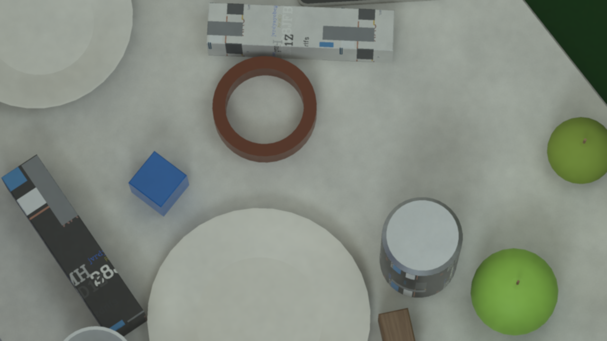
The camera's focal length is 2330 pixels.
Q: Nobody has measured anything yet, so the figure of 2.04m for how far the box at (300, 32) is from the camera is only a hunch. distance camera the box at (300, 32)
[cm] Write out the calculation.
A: True size ≈ 18.0 cm
Endpoints: (207, 28), (393, 36)
Apparent size = √((393 − 207)² + (36 − 28)²) = 186 px
Distance = focal length × true size ÷ apparent size = 2330 × 18.0 ÷ 186 = 225.5 cm
